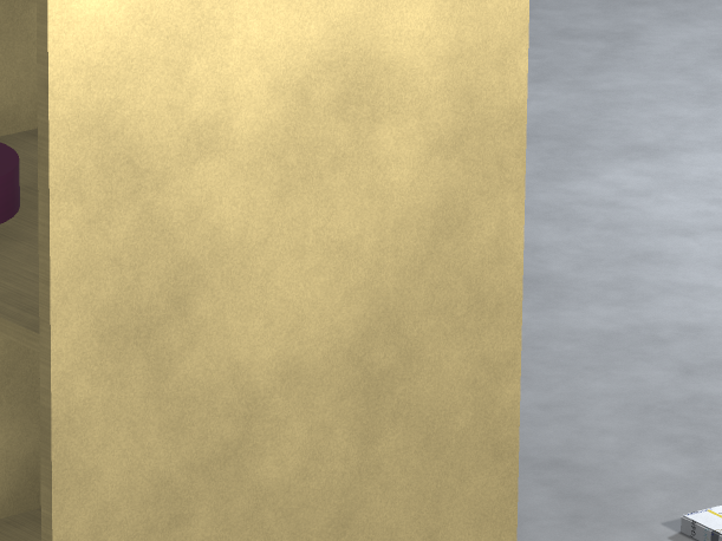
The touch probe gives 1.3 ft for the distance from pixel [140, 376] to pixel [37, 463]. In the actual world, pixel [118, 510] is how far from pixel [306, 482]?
Roughly 0.4 ft
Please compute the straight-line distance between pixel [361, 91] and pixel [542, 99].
Roughly 4.1 ft
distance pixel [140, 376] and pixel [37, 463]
1.3 ft
